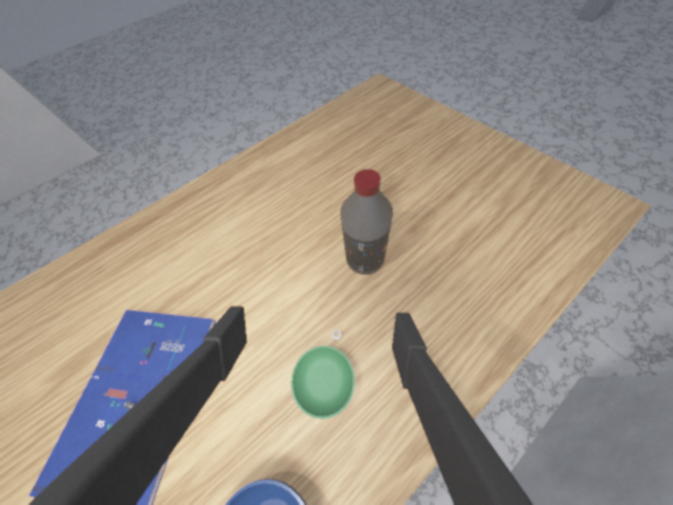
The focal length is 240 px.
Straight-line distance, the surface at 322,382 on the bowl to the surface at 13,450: 449 mm.
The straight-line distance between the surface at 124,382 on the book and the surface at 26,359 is 203 mm.
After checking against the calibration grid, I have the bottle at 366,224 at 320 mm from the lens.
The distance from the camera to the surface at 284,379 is 383 mm.
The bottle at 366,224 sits 320 mm from the camera.
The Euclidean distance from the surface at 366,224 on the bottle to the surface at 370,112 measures 513 mm.
